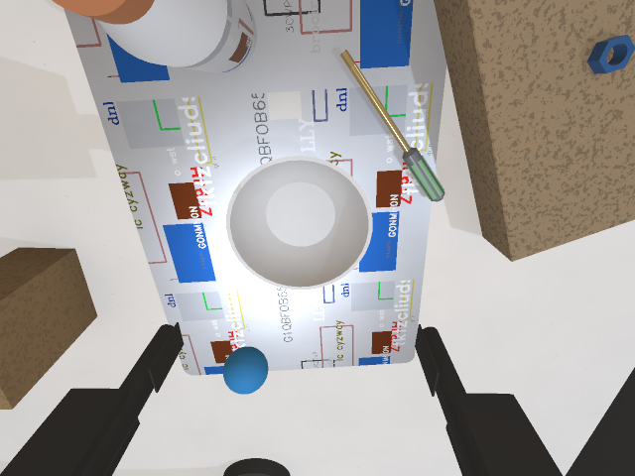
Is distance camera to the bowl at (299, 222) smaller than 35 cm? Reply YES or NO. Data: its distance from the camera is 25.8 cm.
YES.
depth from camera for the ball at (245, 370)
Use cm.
Approximately 28.5 cm.
